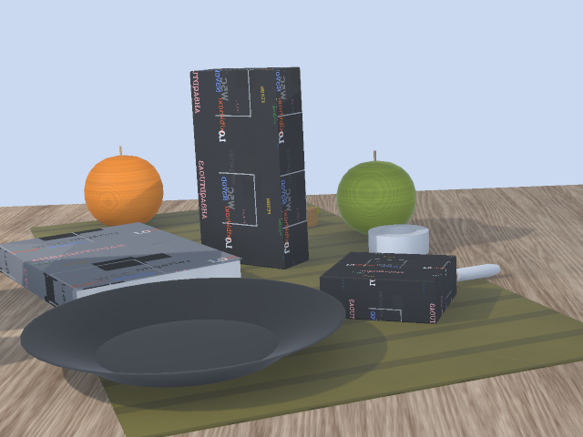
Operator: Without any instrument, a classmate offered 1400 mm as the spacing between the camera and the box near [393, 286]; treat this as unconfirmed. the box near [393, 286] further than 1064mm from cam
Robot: Nope.
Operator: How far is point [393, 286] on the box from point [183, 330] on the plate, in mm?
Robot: 143mm.
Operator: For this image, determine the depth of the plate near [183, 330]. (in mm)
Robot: 649mm.
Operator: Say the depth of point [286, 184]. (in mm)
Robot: 806mm.
